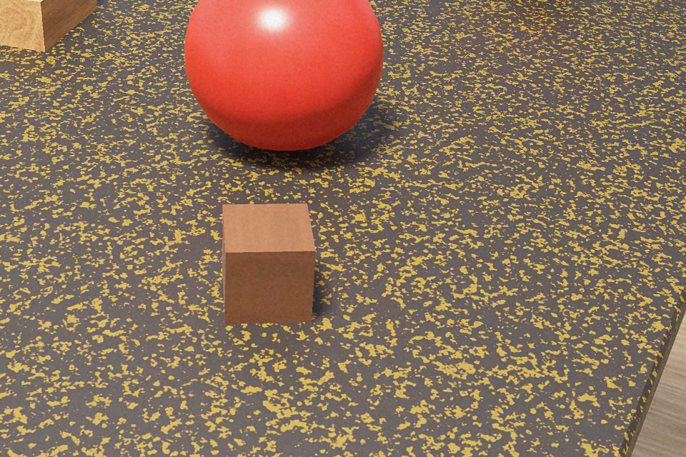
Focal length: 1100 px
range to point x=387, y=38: 58 cm.
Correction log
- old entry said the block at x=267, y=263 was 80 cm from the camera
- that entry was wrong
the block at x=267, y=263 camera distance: 36 cm.
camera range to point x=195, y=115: 50 cm.
